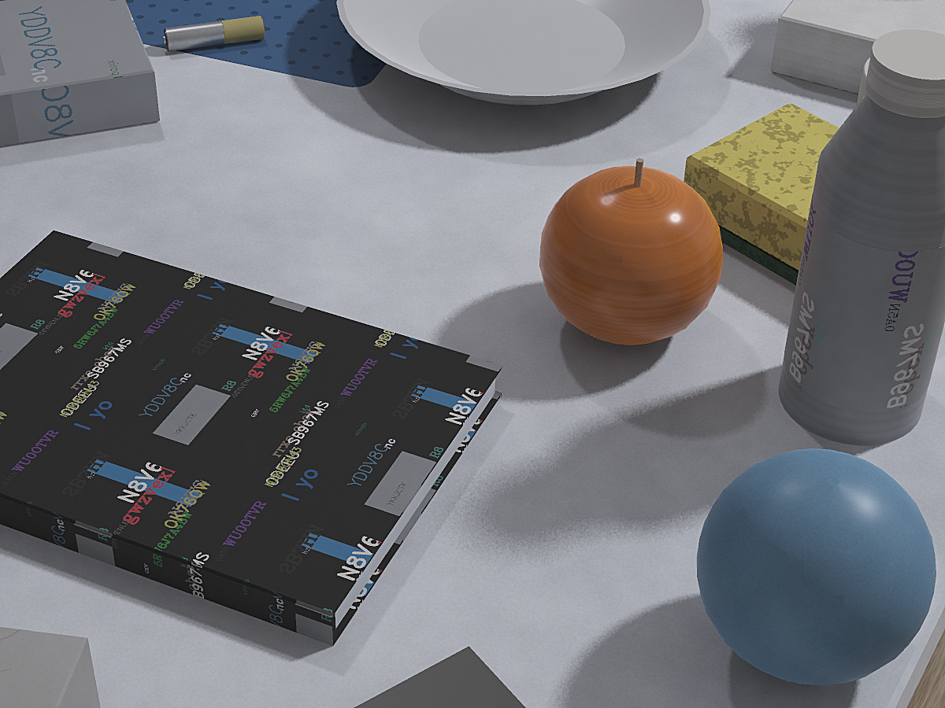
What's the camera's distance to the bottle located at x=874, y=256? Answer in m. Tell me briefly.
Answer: Roughly 0.528 meters.
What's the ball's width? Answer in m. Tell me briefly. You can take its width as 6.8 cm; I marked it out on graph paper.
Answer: 0.068 meters
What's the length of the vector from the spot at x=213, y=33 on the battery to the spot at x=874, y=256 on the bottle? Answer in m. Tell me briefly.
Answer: Straight line: 0.374 meters.
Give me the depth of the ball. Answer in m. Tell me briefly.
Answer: Depth: 0.476 meters.
